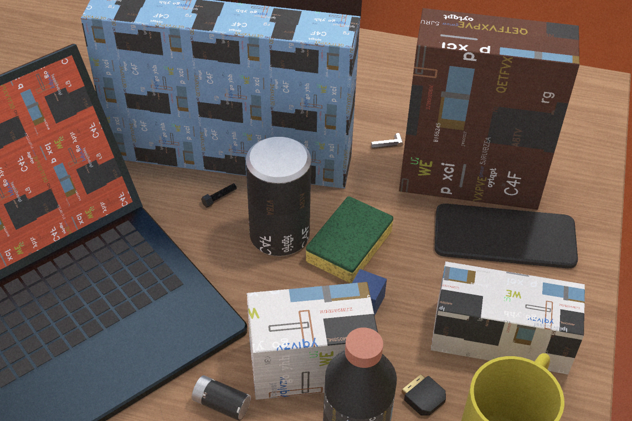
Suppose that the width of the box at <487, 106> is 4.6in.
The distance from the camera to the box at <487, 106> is 28.6in.
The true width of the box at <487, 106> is 4.6in.
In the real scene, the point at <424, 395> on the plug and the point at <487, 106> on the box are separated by 8.8in, point to point.
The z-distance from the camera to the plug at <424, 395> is 26.4in.
